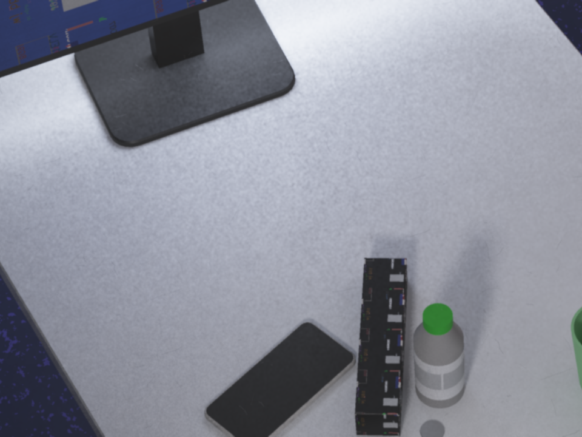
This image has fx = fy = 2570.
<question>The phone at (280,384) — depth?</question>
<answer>About 8.6 ft</answer>
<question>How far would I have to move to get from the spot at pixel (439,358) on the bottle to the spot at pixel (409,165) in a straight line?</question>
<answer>About 1.1 ft</answer>
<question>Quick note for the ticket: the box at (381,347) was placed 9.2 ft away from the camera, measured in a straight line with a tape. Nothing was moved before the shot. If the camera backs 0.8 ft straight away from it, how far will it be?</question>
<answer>10 ft</answer>
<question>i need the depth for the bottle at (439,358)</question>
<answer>About 8.9 ft</answer>
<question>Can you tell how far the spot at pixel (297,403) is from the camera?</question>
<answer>About 9.2 ft</answer>
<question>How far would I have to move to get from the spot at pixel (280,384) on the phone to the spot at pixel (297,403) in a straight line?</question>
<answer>About 0.1 ft</answer>
